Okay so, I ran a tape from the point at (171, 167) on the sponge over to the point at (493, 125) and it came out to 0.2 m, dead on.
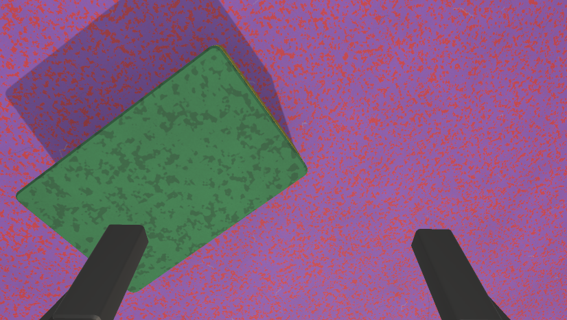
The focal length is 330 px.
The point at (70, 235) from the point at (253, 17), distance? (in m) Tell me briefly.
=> 0.14 m
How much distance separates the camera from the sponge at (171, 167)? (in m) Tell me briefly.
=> 0.15 m from the camera.
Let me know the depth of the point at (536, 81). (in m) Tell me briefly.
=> 0.206 m from the camera.
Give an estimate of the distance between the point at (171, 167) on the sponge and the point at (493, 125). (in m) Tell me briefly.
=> I get 0.2 m.
